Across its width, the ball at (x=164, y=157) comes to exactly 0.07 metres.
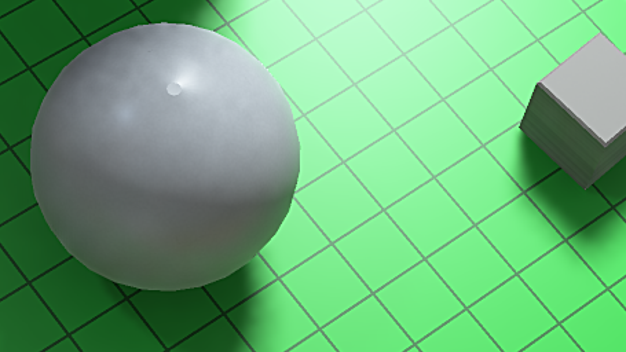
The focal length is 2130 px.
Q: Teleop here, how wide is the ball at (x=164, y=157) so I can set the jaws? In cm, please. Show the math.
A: True size = 7.0 cm (your figure)
There's nothing to calculate: the width is 7.0 cm.
